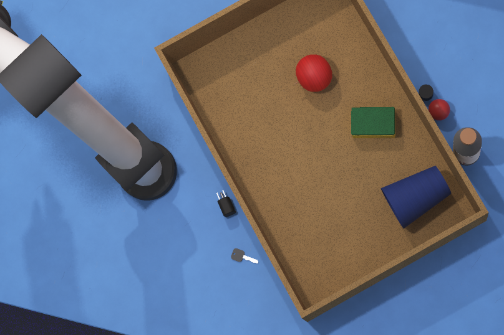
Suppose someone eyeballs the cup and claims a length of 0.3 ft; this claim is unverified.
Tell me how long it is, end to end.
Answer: Around 0.4 ft, longest side.
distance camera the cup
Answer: Its depth is about 8.9 ft.
